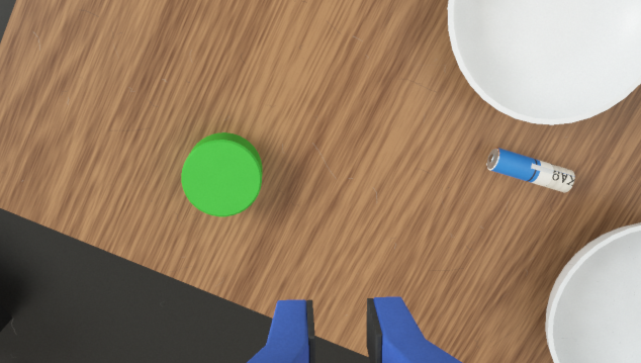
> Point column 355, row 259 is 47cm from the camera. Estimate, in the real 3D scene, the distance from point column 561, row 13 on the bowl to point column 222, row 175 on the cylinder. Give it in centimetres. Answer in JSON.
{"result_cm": 27.7}
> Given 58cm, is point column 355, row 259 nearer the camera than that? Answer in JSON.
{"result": true}
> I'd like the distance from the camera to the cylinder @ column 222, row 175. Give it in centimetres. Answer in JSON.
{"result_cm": 41.1}
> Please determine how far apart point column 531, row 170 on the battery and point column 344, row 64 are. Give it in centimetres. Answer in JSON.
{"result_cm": 16.5}
